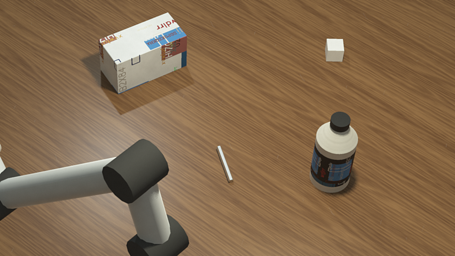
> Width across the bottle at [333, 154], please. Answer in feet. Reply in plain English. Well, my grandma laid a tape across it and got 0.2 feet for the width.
0.2 feet
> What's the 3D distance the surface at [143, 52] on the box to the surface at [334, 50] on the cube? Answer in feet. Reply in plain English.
I get 1.1 feet.
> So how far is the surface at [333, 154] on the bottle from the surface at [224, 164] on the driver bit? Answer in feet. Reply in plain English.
Straight line: 0.6 feet.
